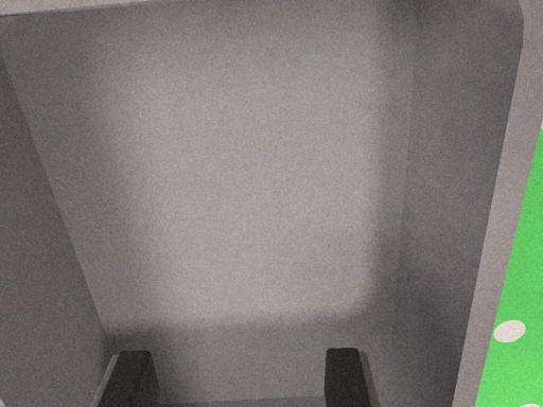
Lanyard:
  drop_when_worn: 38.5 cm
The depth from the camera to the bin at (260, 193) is 15.7 cm.
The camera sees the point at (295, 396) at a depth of 21.3 cm.
